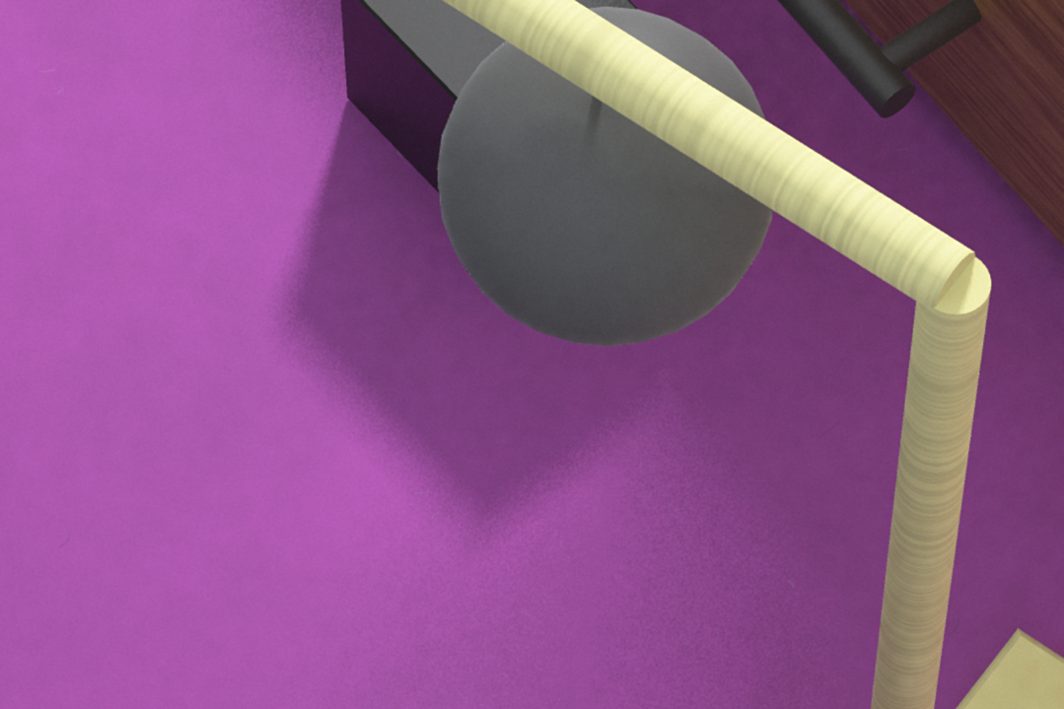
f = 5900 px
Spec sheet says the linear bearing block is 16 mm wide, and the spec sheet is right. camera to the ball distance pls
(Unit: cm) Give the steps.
True span: about 6.3 cm
Opposite edges: (442, 136), (712, 308)
Span in pixels = sqrt((712 - 442)^2 + (308 - 136)^2) = 320 px
Depth = focal length * true span / span in pixels = 5900 * 6.3 / 320 = 116.2 cm
